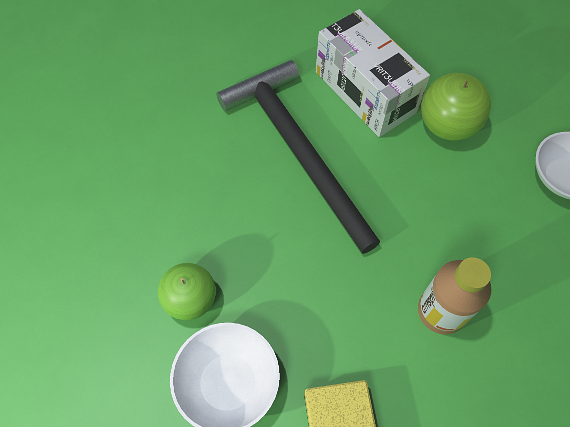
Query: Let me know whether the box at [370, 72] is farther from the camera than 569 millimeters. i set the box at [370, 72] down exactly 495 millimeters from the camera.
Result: no
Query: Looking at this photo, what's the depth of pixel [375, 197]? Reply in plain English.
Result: The camera is 503 millimeters from pixel [375, 197].
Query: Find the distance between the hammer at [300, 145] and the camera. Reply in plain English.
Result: It's 506 millimeters away.
